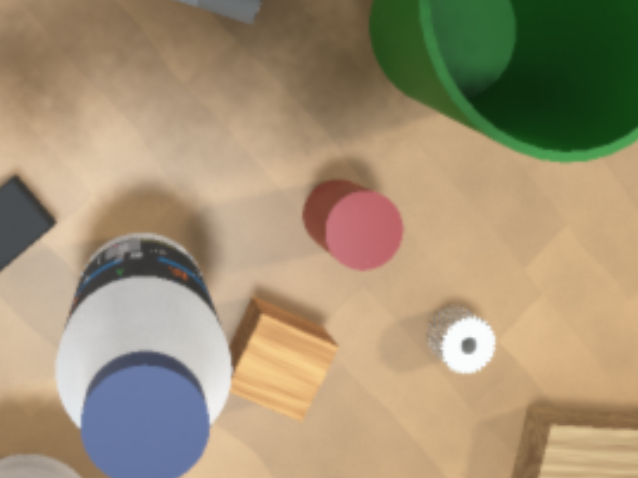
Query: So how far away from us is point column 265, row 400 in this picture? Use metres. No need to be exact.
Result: 0.35
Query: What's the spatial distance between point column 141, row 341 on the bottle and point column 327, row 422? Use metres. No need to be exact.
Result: 0.16
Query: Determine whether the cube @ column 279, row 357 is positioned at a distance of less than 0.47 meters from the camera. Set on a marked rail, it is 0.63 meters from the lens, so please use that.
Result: No
